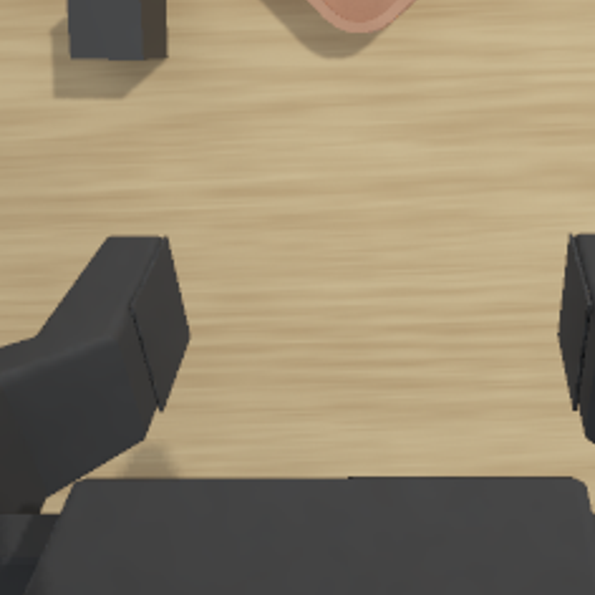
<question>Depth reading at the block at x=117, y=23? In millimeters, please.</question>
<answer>310 millimeters</answer>
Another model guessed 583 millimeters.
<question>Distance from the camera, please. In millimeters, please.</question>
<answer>310 millimeters</answer>
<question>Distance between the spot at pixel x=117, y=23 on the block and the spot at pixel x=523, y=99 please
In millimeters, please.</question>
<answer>175 millimeters</answer>
